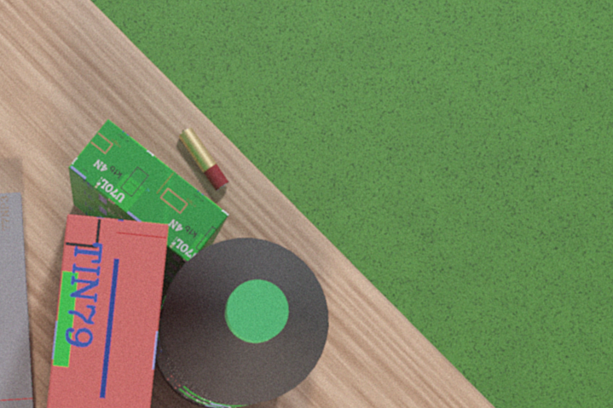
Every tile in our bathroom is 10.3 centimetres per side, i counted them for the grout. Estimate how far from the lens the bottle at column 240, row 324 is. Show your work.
Real size ≈ 8.8 cm
Edges: (160, 316), (328, 333)
Apparent size = √((328 − 160)² + (333 − 316)²) = 169 px
Focal length ≈ 1910 px
Depth = focal length × real size / apparent size = 1910 × 8.8 / 169 = 99.5 cm
